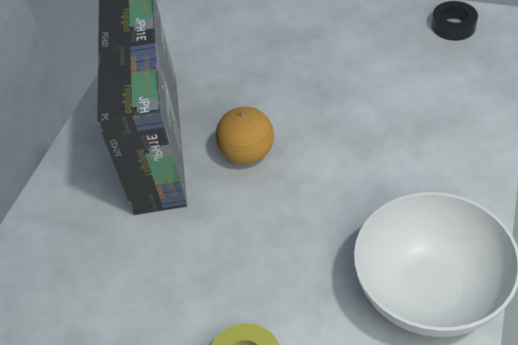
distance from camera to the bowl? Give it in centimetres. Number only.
69.2
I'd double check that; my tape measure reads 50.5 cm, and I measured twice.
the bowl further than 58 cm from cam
no
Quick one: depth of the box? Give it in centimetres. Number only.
47.7
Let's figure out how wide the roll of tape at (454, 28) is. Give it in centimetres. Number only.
4.1
